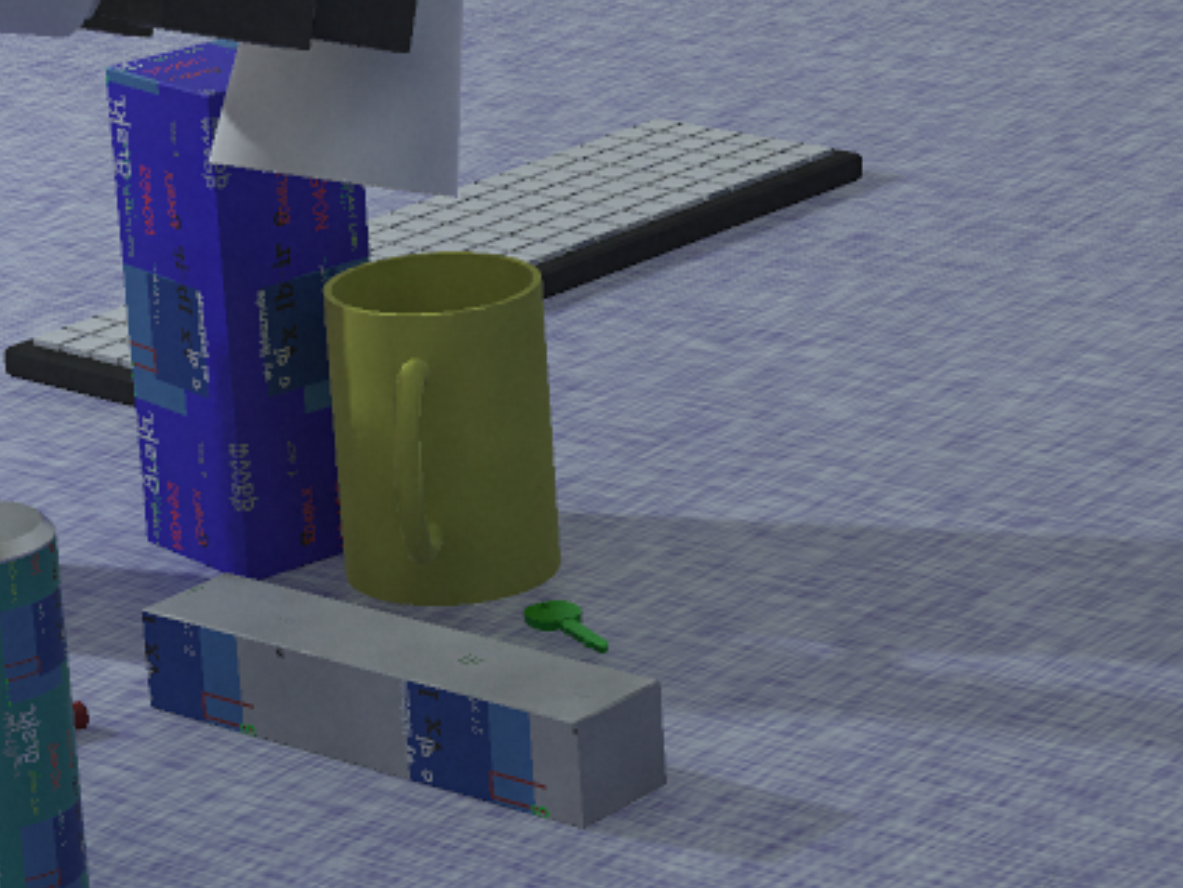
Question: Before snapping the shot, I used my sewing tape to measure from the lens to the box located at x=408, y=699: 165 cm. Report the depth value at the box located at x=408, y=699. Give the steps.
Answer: Distance = 165.0 cm, as given
So the depth is 165.0 cm.
